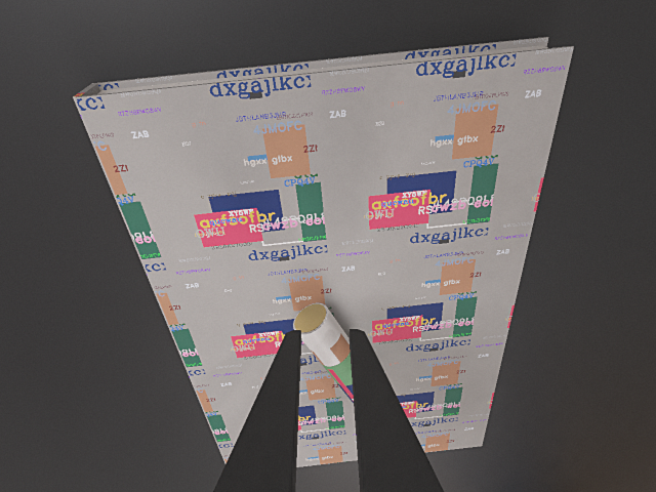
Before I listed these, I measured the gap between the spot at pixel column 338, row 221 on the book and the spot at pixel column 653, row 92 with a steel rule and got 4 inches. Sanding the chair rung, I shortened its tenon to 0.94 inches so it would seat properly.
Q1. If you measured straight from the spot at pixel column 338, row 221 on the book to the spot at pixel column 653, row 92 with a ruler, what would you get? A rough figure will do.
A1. Straight line: 4 inches.

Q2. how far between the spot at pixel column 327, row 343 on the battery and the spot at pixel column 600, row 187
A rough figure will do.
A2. It comes to 4 inches.

